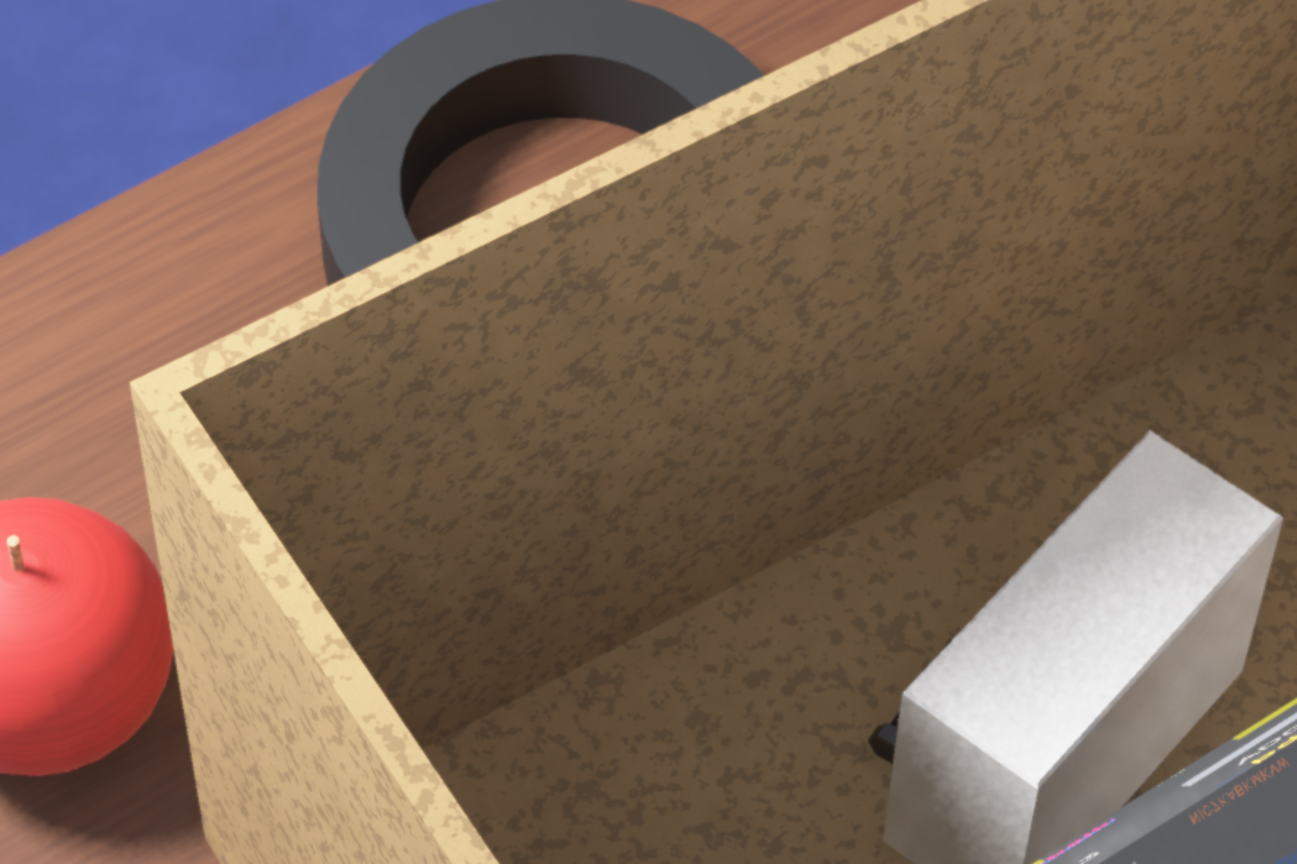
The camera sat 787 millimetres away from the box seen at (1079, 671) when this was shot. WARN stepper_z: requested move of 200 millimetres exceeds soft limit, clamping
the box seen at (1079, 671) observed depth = 787 millimetres.
